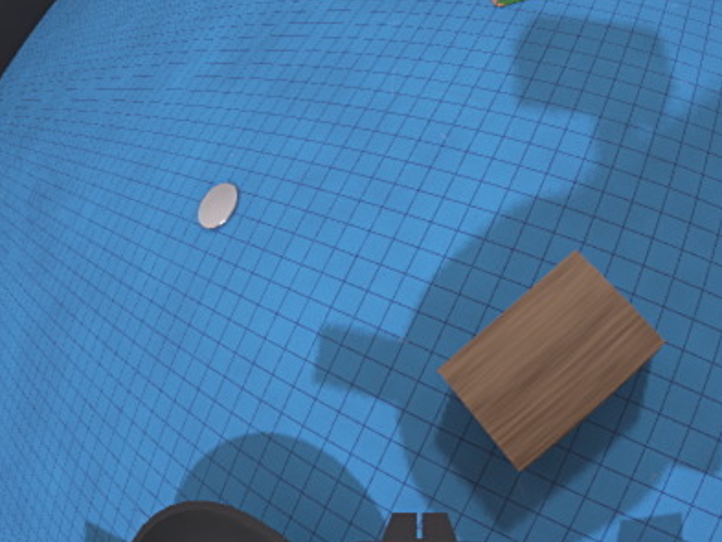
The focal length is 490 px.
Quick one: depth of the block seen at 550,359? 11.3 centimeters
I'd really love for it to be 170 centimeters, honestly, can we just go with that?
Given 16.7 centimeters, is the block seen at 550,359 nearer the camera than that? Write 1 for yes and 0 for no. 1
